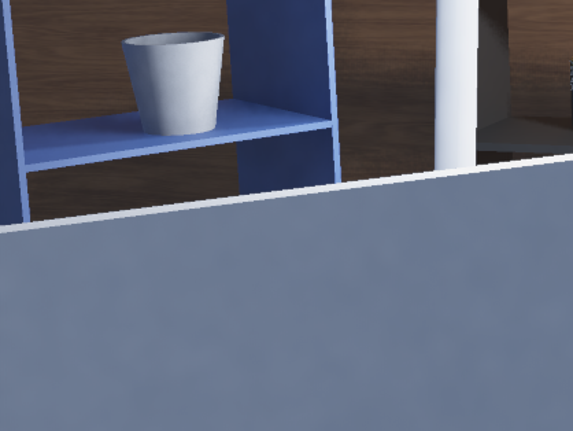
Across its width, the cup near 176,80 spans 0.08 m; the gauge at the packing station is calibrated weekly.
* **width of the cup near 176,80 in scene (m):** 0.08
